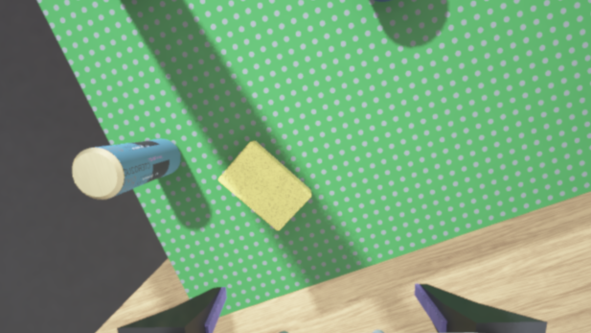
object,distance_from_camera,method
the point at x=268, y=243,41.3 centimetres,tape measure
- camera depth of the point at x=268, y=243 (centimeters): 41.3
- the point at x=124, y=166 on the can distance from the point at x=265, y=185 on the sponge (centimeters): 16.7
